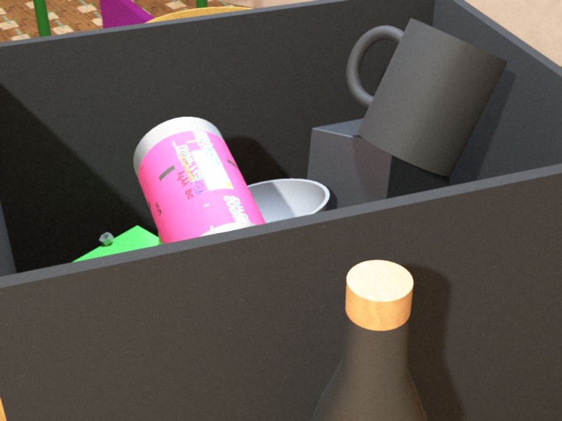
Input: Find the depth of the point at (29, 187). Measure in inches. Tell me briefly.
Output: Close to 28.1 inches.
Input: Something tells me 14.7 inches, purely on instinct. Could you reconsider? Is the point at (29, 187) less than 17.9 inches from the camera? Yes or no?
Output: no
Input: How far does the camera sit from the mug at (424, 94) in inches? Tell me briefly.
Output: Around 22.3 inches.
